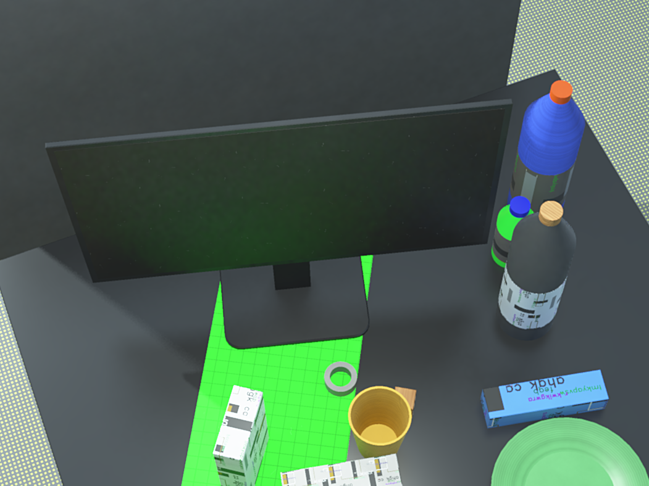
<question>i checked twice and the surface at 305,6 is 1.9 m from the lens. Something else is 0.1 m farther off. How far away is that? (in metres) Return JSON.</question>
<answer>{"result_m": 2}</answer>
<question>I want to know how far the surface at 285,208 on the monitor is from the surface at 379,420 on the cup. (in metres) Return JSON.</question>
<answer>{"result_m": 0.31}</answer>
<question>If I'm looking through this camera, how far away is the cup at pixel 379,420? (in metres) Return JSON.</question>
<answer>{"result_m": 1.75}</answer>
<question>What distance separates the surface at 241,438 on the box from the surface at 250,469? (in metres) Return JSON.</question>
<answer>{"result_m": 0.08}</answer>
